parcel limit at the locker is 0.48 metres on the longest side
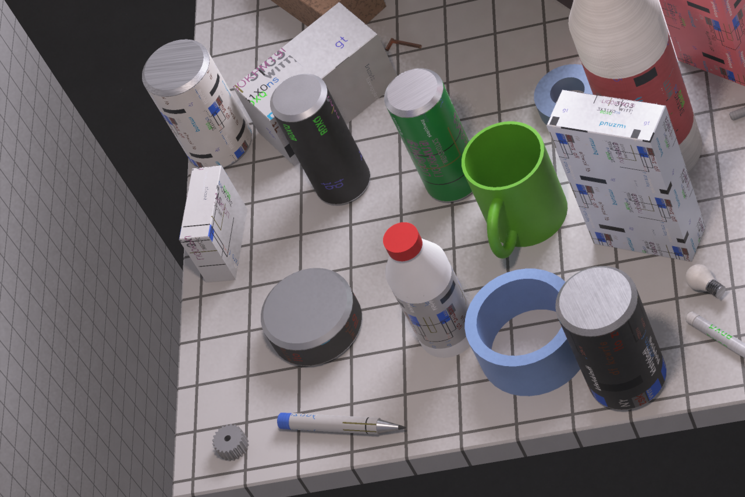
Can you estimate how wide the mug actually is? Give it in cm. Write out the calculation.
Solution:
Distance from the camera ≈ 195.0 cm
Endpoints: (476, 200), (553, 169)
Size in the image = √((553 - 476)² + (200 - 169)²) = 83 px
Focal length ≈ 2280 px
Actual size = distance from the camera × size in the image / focal length = 195.0 × 83 / 2280 = 7.1 cm
